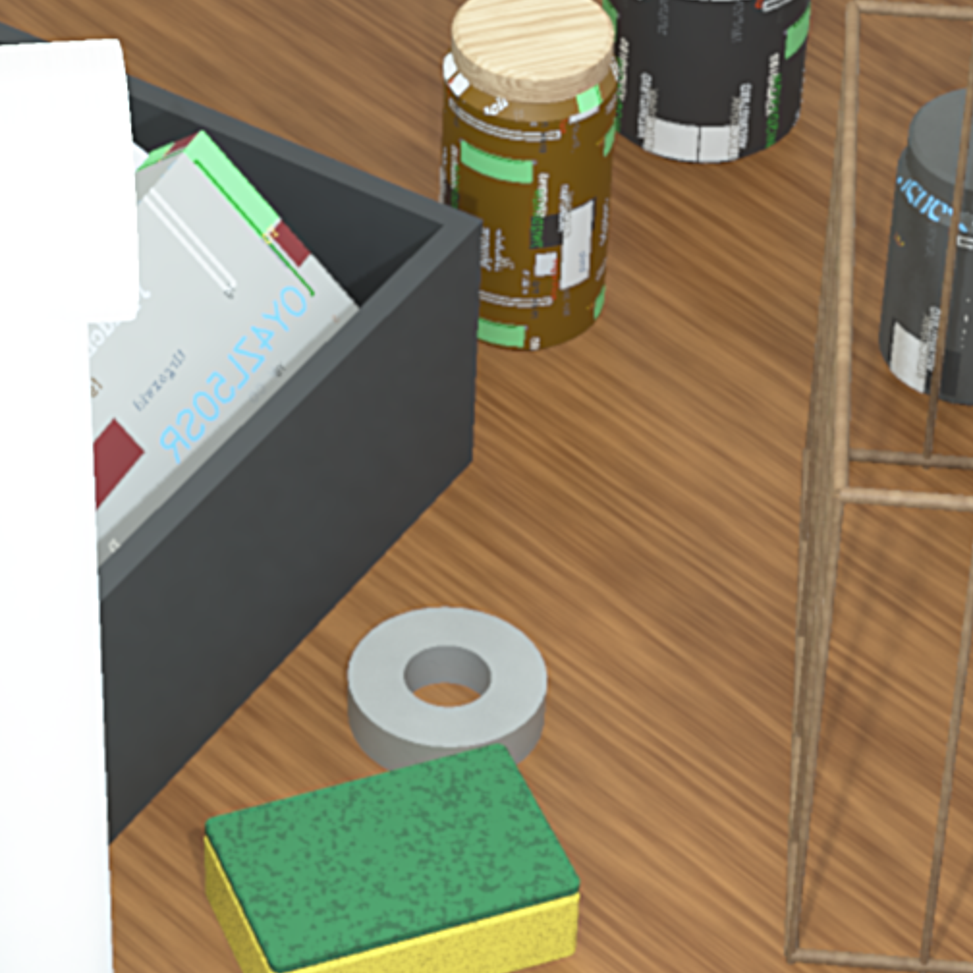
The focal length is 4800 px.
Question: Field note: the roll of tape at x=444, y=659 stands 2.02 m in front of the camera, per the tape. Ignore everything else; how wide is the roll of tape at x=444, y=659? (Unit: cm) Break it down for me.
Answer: Distance = 202.0 cm (from the question)
Edge pixels: (348, 689), (545, 689)
Span in the image = 545 - 348 = 197 px
True span = distance × span in the image / focal length = 202.0 × 197 / 4800 = 8.3 cm
